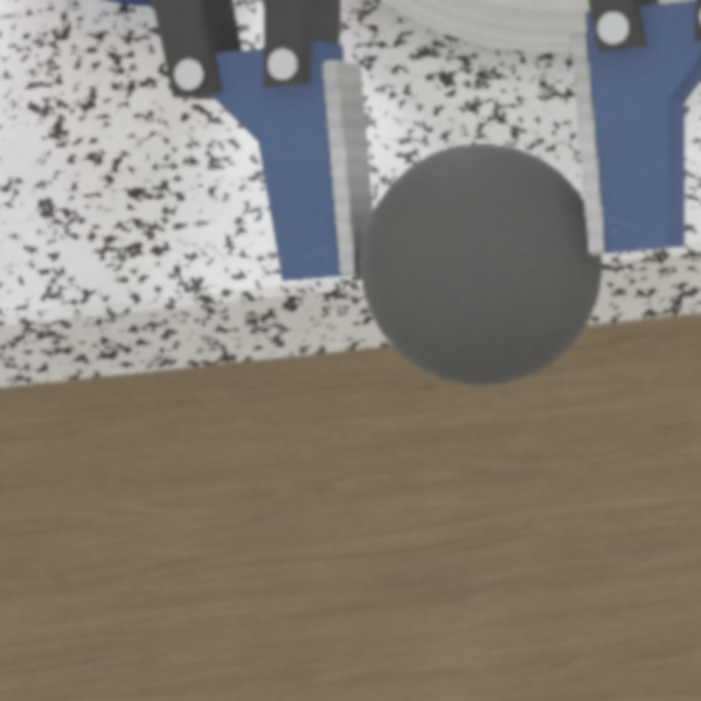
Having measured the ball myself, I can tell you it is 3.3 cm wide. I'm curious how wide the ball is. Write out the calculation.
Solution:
Actual size: about 3.3 cm (given)
Answer: 3.3 cm
